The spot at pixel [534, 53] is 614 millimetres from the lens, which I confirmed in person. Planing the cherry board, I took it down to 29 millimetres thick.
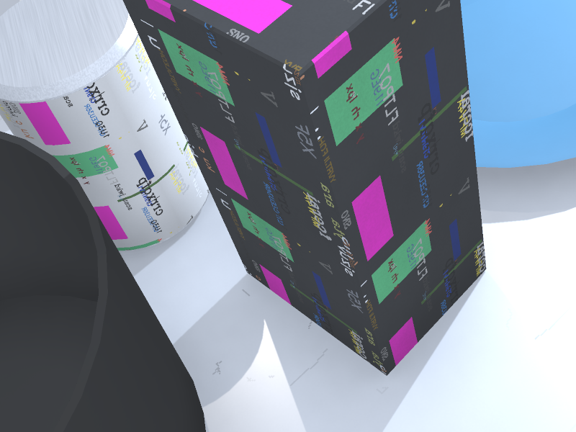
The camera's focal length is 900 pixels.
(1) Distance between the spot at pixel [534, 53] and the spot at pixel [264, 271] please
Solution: 248 millimetres.
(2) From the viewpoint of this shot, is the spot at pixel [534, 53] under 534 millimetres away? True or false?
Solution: False.
